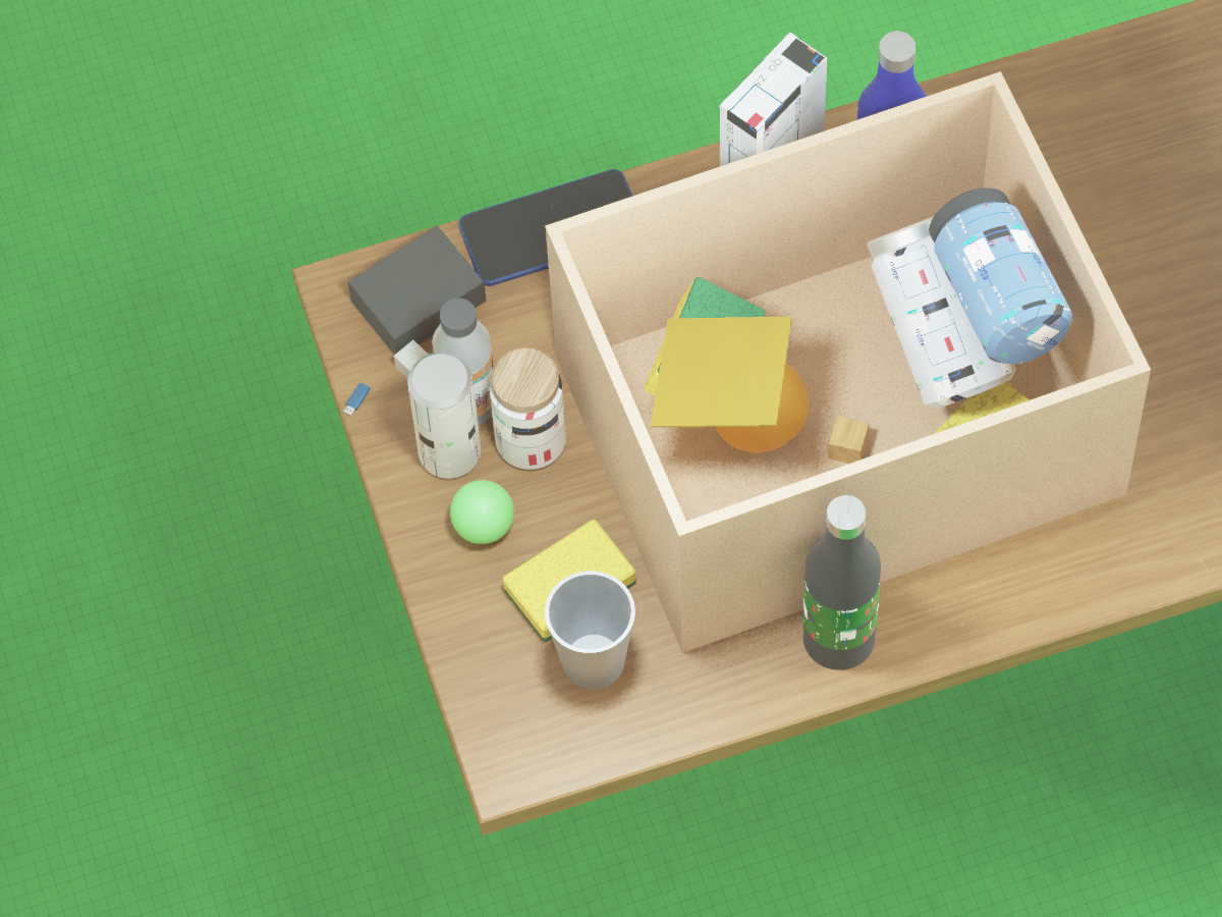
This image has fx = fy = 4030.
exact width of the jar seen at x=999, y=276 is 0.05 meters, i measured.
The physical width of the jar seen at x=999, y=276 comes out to 0.05 meters.
